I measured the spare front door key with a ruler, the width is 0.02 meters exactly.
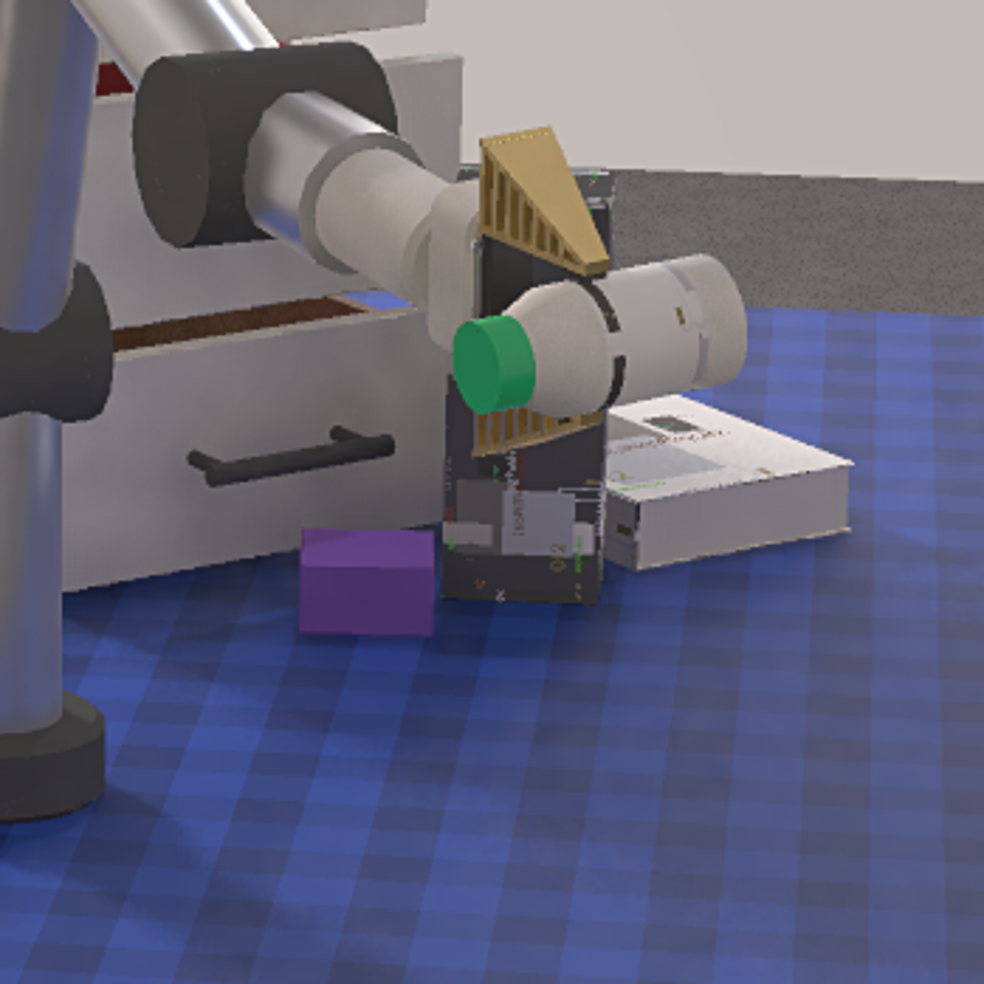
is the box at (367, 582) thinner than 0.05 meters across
no
